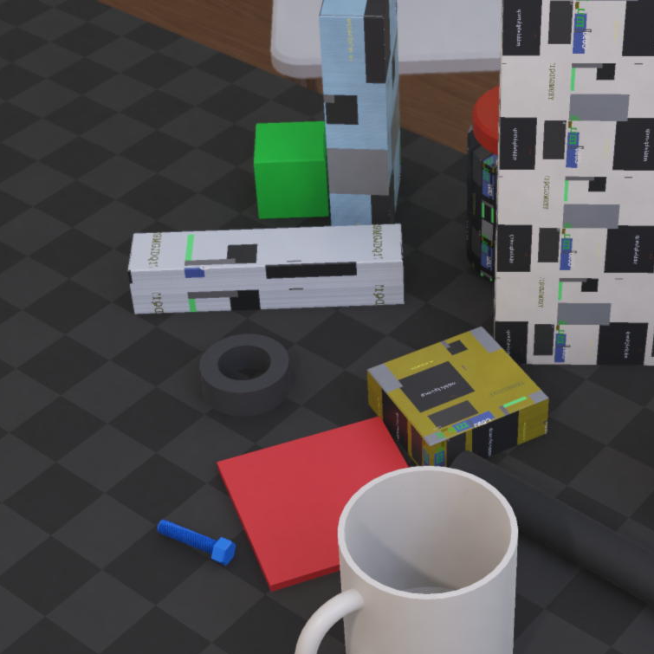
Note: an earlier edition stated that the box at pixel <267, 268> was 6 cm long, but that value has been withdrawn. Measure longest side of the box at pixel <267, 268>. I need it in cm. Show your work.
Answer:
Depth ~ 98.6 cm
Edges: (128, 274), (402, 264)
Apparent size = sqrt((402 - 128)**2 + (274 - 264)**2) = 274 px
Focal length ~ 1570 px
True size = depth * apparent size / focal length = 98.6 * 274 / 1570 = 17.2 cm
